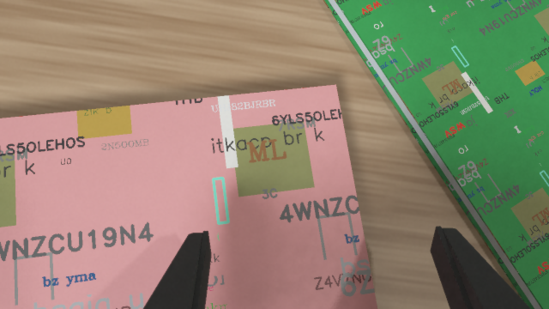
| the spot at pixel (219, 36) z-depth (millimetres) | 204 |
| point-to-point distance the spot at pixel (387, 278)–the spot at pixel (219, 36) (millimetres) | 114 |
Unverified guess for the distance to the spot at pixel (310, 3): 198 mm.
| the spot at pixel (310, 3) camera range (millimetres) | 212 |
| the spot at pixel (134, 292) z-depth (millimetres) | 165 |
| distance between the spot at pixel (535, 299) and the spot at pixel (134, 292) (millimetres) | 140 |
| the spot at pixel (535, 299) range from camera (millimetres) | 181 |
